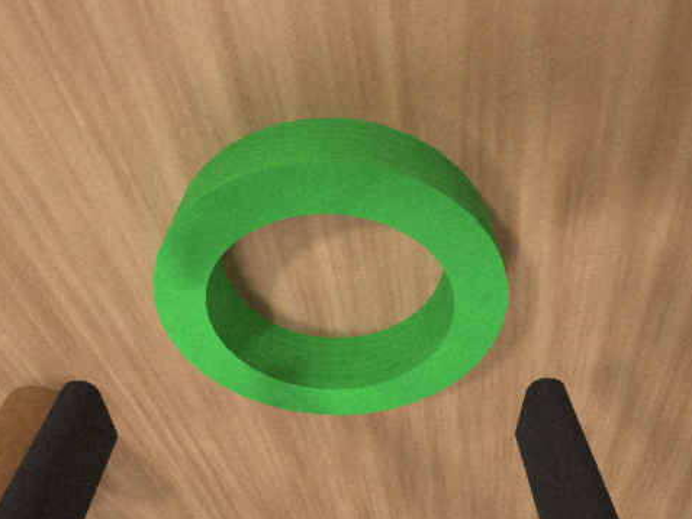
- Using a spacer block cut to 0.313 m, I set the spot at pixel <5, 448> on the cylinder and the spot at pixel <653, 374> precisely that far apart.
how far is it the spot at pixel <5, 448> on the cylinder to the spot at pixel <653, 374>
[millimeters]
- 313 mm
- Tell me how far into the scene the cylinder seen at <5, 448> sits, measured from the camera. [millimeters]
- 257 mm
